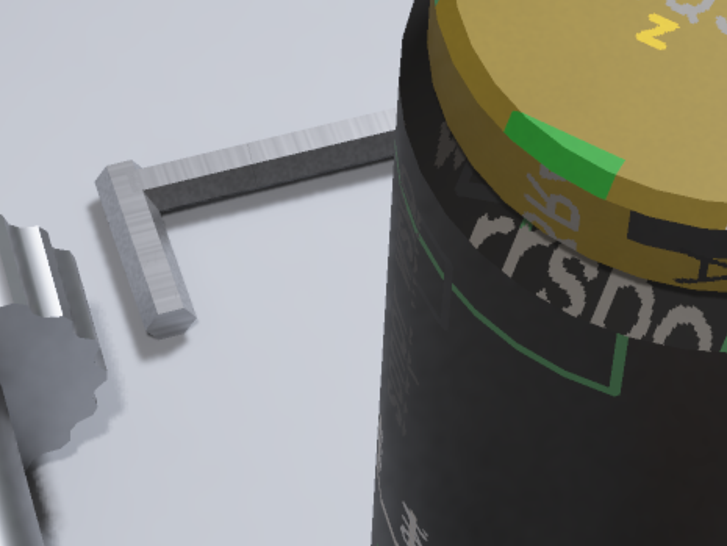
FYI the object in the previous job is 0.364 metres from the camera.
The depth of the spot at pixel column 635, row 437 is 0.447 metres.
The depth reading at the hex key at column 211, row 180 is 0.597 metres.
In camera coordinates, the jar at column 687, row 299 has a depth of 0.431 metres.
